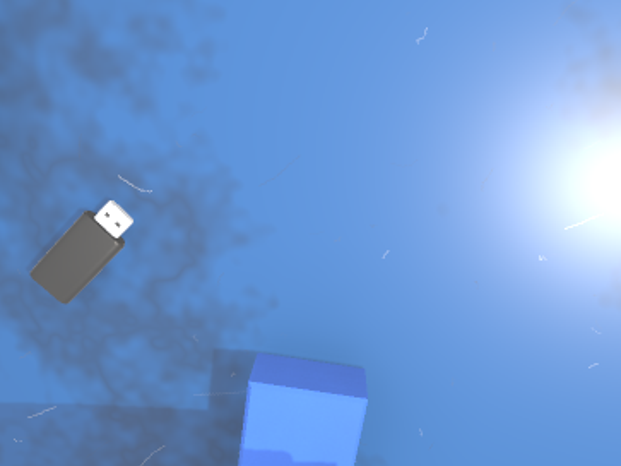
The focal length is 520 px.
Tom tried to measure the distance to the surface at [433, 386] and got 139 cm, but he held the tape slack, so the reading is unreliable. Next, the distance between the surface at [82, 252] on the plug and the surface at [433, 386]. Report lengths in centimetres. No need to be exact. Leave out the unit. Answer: 11
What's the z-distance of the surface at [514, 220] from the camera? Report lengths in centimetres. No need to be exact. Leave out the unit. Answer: 14
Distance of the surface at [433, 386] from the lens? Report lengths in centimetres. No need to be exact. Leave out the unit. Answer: 16
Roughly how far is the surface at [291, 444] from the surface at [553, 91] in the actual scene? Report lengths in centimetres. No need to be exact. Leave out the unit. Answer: 12
